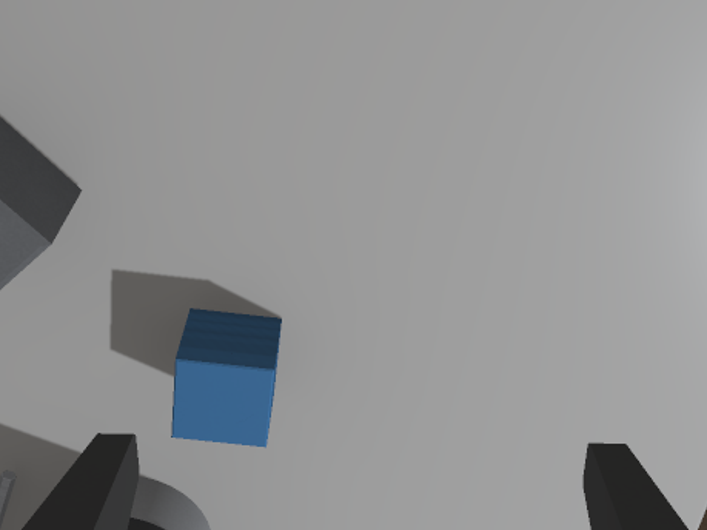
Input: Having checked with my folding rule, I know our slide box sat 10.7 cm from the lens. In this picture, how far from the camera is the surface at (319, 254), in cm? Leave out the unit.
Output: 24.5
